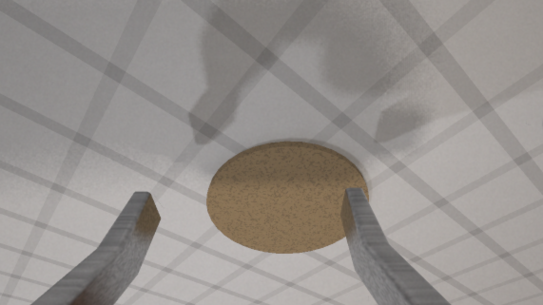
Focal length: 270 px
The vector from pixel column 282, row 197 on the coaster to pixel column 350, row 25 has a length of 8.4 centimetres.
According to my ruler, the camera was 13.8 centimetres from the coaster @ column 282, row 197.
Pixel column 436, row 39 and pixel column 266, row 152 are 7.6 centimetres apart.
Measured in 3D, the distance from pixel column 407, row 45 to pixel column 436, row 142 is 5 centimetres.
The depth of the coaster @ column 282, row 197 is 13.8 centimetres.
